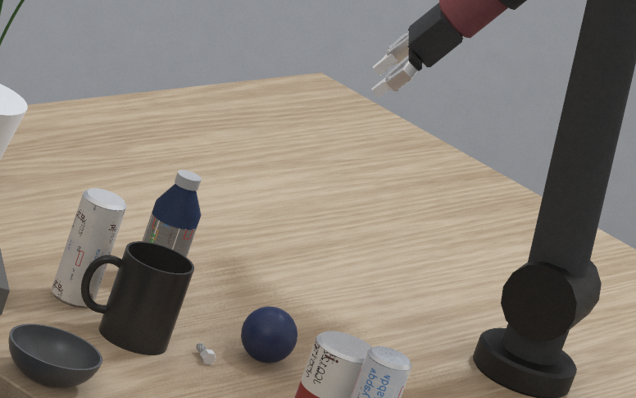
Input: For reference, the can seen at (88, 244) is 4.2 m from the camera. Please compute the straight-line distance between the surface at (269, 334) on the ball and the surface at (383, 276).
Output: 0.47 m.
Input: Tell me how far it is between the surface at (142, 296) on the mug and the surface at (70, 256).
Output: 0.12 m.
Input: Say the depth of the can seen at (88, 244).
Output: 4.2 m.
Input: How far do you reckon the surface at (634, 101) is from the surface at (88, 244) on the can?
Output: 3.26 m.
